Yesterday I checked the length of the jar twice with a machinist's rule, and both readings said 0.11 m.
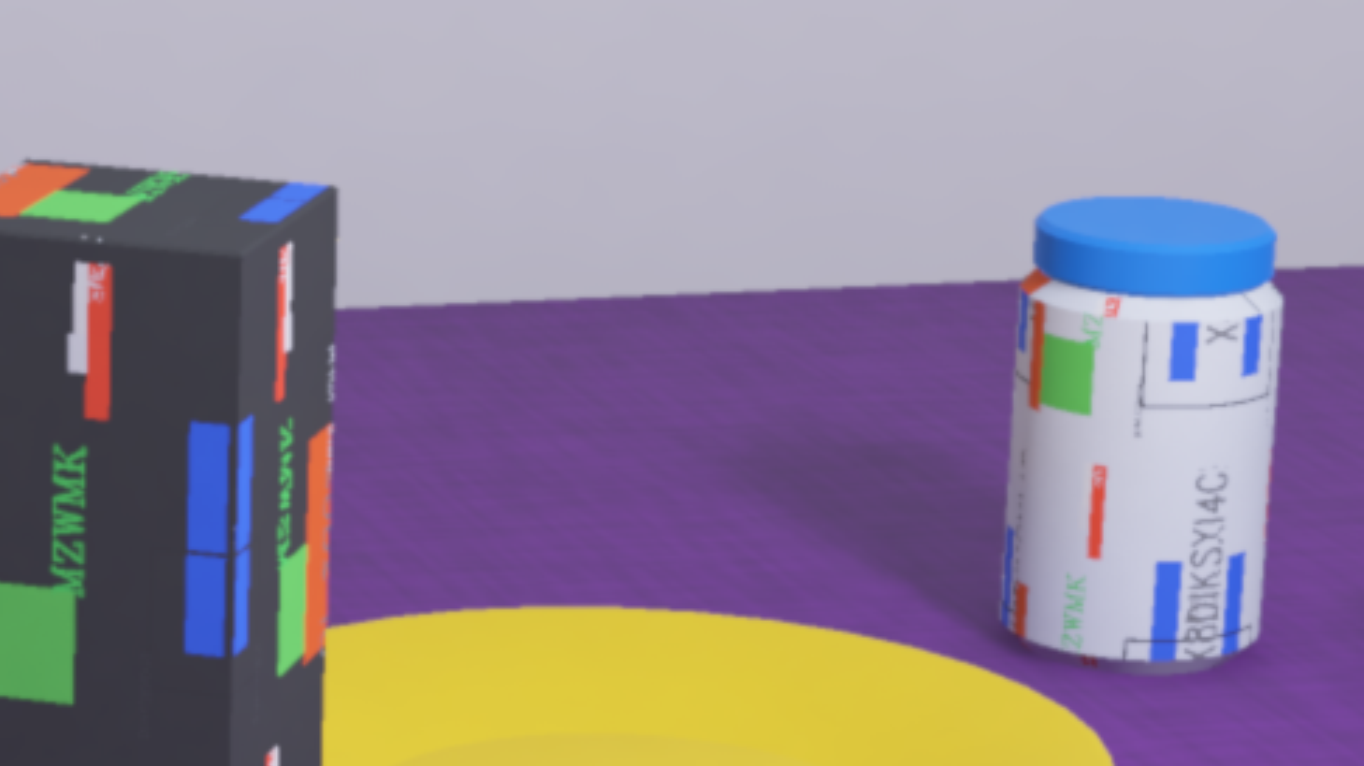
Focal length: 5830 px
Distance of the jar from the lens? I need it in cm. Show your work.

True span ≈ 11.0 cm (as stated)
Endpoints: (1128, 673), (1157, 197)
Apparent span = √((1157 − 1128)² + (673 − 197)²) = 477 px
Depth = focal length × true span / apparent span = 5830 × 11.0 / 477 = 134.4 cm
